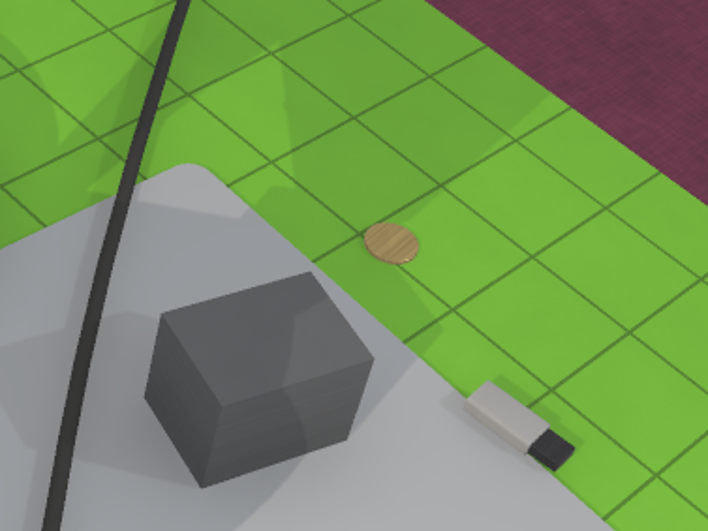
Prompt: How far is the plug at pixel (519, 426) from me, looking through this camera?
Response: Looks like 0.649 m.

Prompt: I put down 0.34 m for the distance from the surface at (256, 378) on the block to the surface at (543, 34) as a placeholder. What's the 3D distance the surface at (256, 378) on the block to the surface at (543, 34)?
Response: 1.402 m or so.

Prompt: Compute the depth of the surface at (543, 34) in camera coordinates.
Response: Roughly 1.943 m.

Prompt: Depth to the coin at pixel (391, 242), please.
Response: The camera is 0.714 m from the coin at pixel (391, 242).

